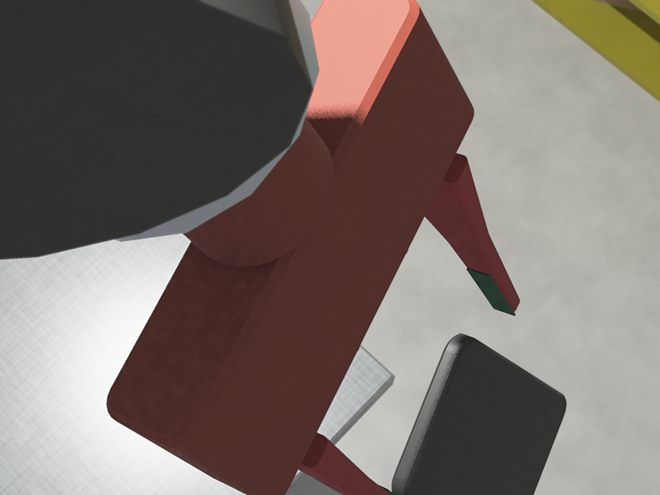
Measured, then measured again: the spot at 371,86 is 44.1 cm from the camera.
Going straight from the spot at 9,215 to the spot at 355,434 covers 174.1 cm.
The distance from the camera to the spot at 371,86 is 44.1 cm.
